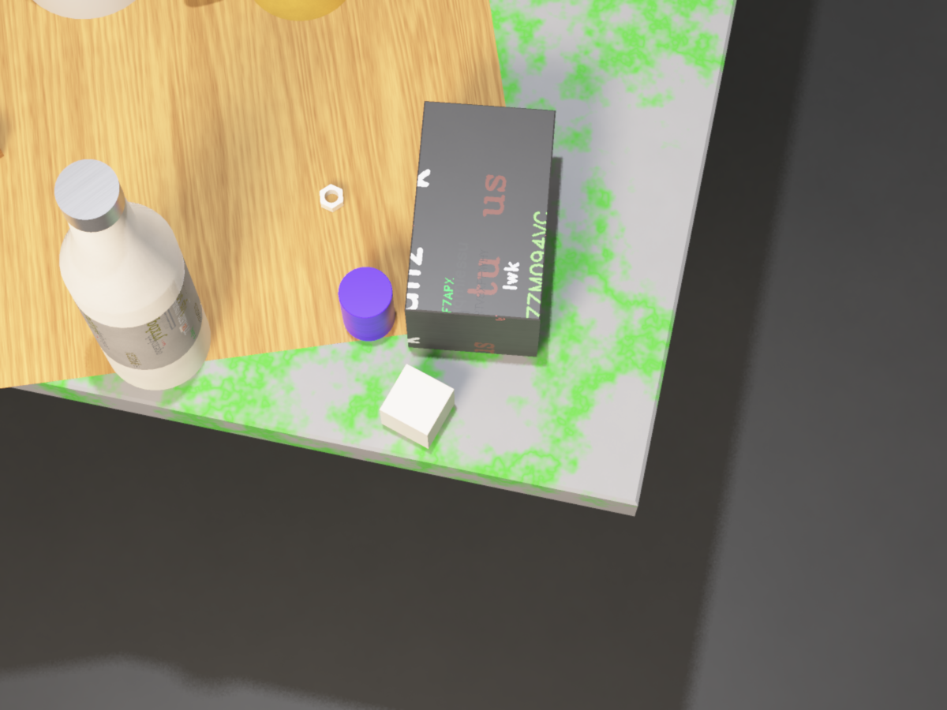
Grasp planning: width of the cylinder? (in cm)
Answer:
2.9 centimeters
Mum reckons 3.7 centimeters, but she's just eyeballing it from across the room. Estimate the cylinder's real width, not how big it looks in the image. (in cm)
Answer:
2.9 centimeters
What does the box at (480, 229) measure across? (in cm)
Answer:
7.2 centimeters
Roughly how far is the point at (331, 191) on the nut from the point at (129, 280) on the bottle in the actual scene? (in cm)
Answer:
20.8 centimeters
